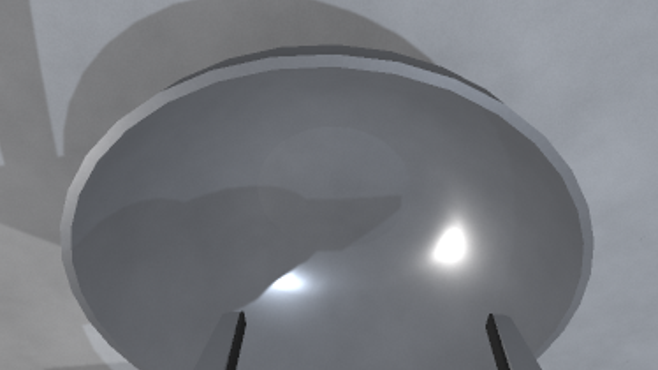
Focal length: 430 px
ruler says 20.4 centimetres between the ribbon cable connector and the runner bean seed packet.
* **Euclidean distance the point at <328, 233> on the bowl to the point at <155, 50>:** 10.7 centimetres
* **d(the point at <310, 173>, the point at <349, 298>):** 7 centimetres
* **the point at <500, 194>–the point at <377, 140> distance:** 5.2 centimetres
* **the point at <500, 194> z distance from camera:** 16.4 centimetres
